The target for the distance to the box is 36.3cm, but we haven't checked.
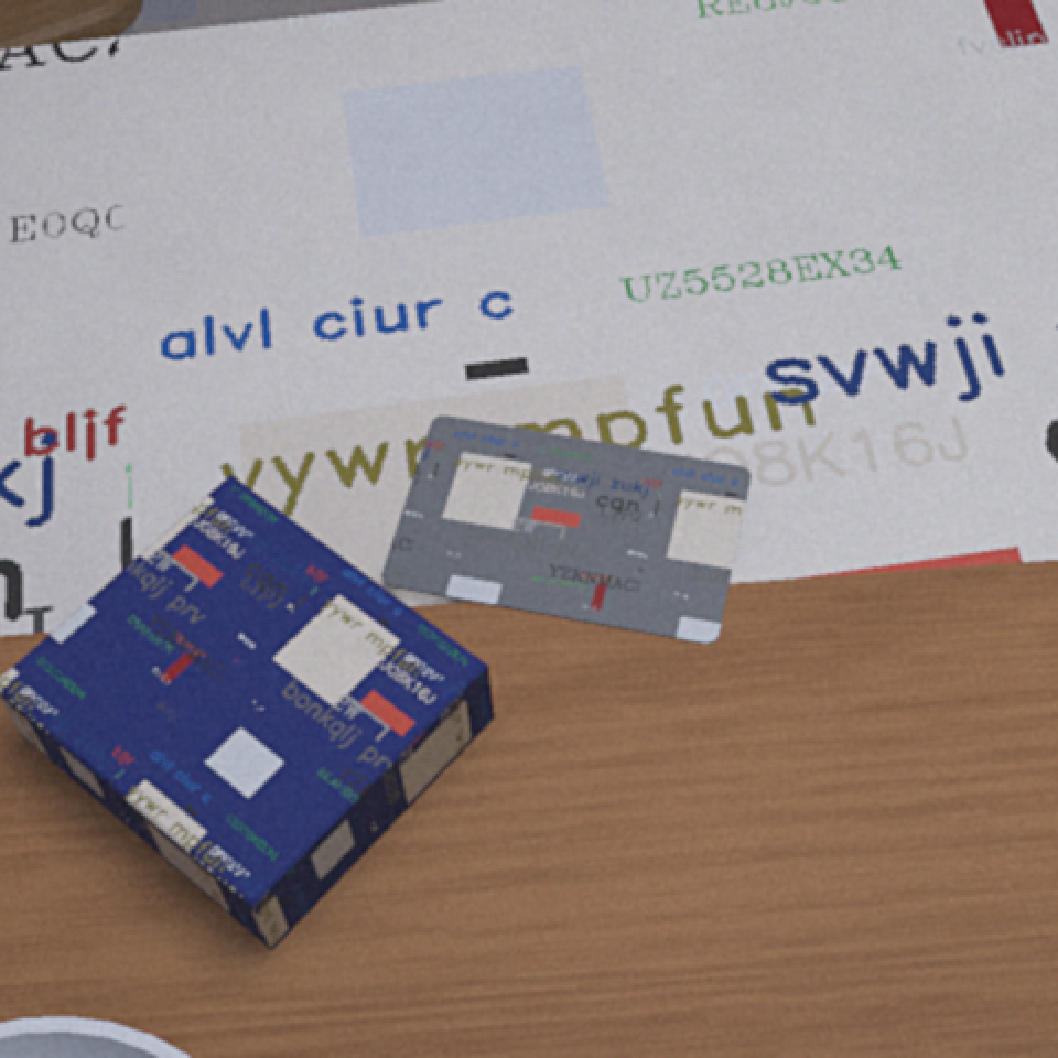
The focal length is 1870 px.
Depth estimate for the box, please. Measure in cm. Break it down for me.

Physical size ~ 8.7 cm
Opposite edges: (113, 579), (394, 821)
Apparent size = sqrt((394 - 113)**2 + (821 - 579)**2) = 371 px
Depth = focal length * physical size / apparent size = 1870 * 8.7 / 371 = 43.9 cm
